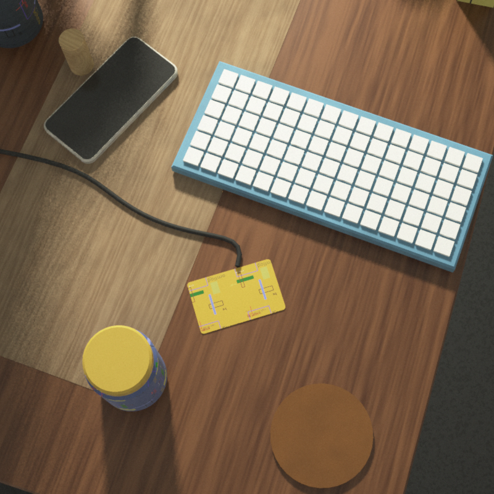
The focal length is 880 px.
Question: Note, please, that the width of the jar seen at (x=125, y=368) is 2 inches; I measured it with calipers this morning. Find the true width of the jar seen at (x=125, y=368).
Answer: 2 inches

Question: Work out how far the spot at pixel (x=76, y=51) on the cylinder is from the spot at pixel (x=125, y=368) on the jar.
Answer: 11.3 inches

